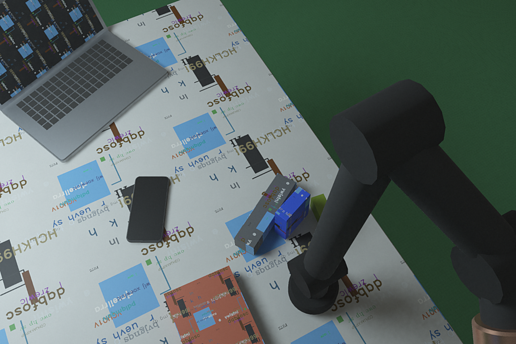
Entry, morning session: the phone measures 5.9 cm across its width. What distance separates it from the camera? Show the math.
Physical size = 5.9 cm (given)
Edge pixels: (131, 207), (165, 211)
Size in the image = √((165 − 131)² + (211 − 207)²) = 34 px
Focal length ≈ 540 px
Distance from the camera = focal length × physical size ÷ size in the image = 540 × 5.9 ÷ 34 = 93.7 cm
